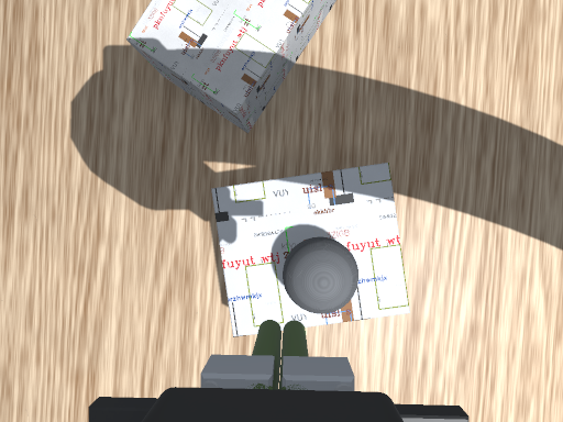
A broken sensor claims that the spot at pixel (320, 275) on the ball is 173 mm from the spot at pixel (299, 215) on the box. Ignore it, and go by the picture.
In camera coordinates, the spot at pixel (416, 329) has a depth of 356 mm.
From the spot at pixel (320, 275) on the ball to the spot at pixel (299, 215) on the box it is 69 mm.
